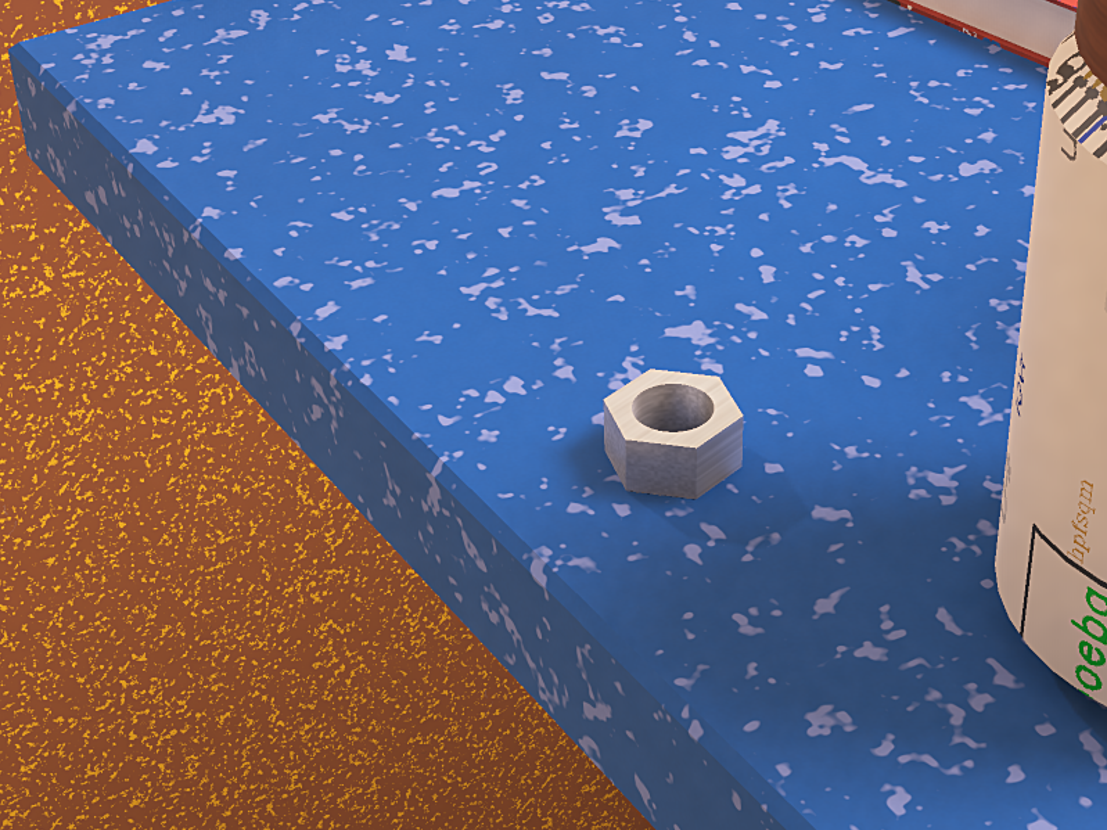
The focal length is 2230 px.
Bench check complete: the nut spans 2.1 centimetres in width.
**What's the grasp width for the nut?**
2.1 centimetres wide.

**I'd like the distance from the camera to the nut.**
Depth: 33.6 centimetres.

